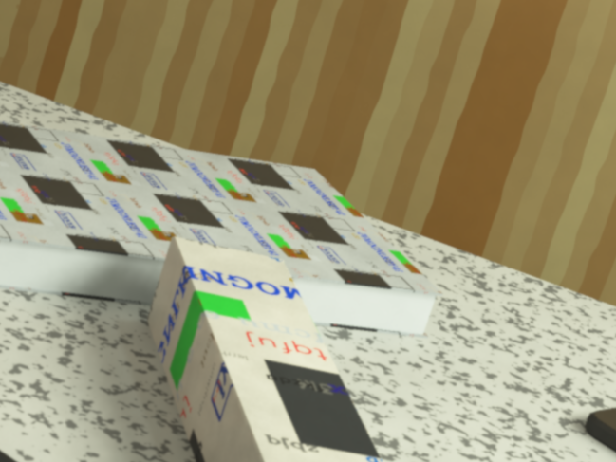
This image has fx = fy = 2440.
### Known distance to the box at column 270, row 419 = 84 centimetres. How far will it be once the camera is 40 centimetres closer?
44 centimetres.

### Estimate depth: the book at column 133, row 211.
~105.2 centimetres.

